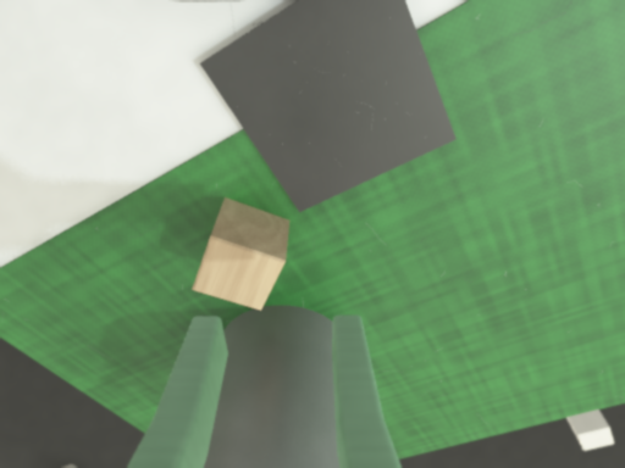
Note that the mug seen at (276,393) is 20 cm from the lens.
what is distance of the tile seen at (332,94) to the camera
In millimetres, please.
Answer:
171 mm.
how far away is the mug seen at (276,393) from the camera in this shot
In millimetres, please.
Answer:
200 mm.
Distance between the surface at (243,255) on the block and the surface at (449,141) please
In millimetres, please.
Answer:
106 mm.
